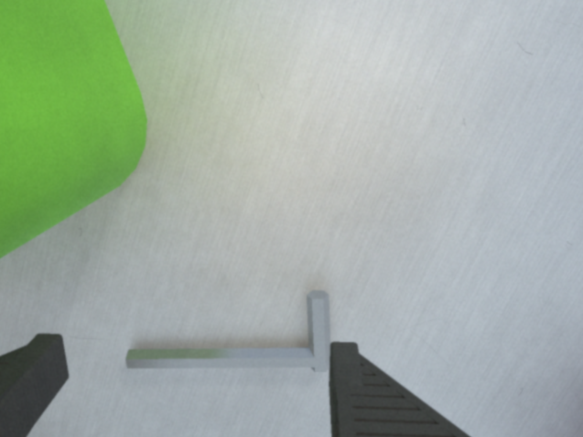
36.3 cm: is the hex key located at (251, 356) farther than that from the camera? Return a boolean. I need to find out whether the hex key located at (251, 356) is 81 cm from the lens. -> false
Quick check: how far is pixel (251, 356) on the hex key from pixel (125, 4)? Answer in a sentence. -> The straight-line distance between pixel (251, 356) on the hex key and pixel (125, 4) is 11.5 cm.
